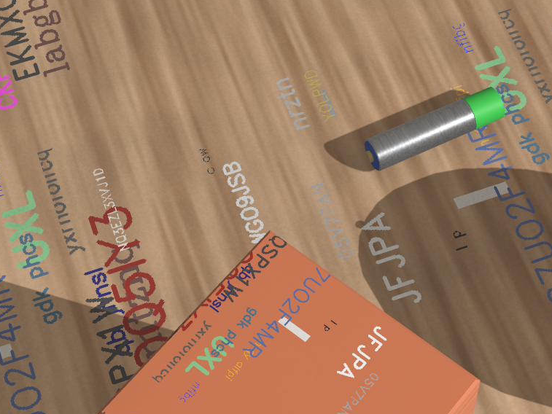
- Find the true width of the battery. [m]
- Something like 0.01 meters.
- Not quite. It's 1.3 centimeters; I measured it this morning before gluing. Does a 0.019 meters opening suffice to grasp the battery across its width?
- Yes
